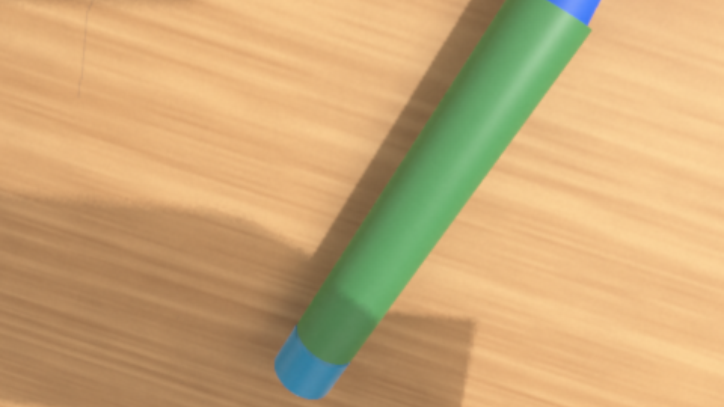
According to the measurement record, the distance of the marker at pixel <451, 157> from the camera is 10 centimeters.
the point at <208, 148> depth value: 12 centimeters.
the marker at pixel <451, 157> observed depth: 10 centimeters.
